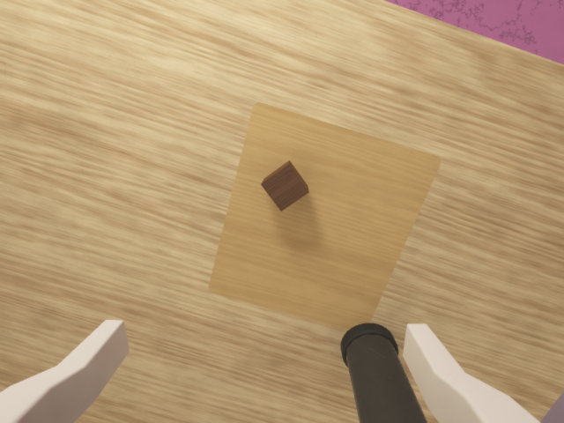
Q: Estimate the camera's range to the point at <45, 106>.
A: 41 centimeters from the camera.
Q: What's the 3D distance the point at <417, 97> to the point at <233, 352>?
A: Roughly 48 centimeters.
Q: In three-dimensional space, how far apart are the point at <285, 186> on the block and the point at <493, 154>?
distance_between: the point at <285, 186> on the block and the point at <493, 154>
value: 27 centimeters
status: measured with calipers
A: Straight line: 27 centimeters.
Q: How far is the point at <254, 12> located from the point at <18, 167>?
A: I get 38 centimeters.
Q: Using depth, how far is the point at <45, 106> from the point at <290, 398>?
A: Straight line: 57 centimeters.
